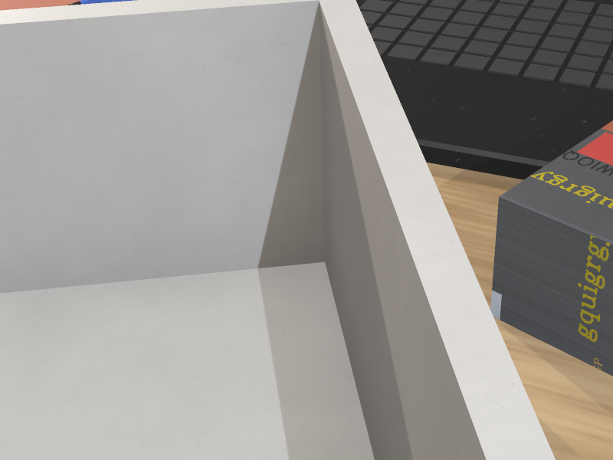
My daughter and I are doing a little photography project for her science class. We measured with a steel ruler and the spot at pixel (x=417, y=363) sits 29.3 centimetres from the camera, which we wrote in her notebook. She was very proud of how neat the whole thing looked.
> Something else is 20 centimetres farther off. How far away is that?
49.3 centimetres
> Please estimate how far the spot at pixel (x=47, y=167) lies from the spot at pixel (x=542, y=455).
27.5 centimetres
